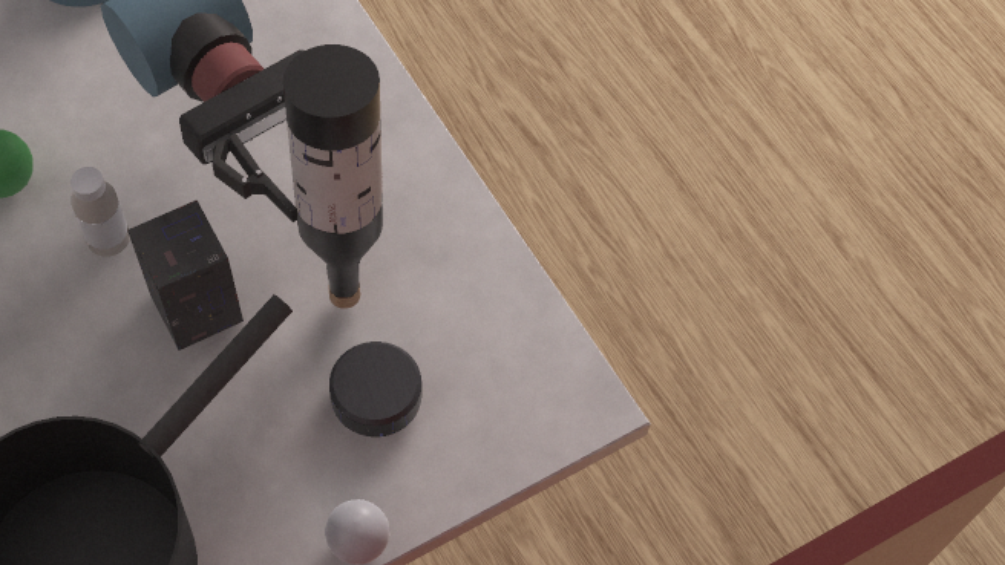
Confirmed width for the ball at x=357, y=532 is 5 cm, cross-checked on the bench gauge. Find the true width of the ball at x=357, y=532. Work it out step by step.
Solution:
Real size ≈ 5.0 cm, as given
So the width is 5.0 cm.
